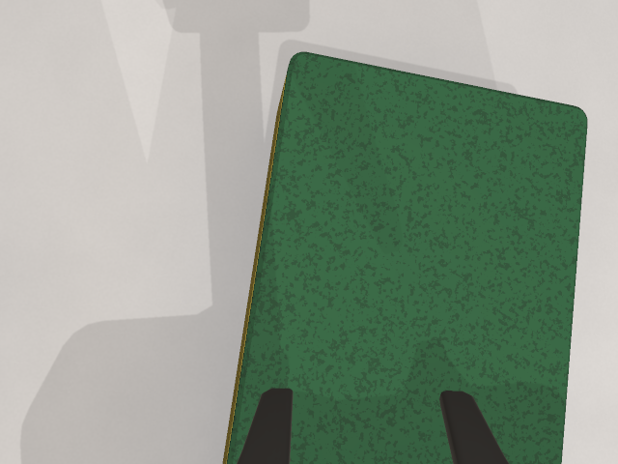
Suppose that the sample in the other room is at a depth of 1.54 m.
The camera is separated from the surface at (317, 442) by 0.11 m.
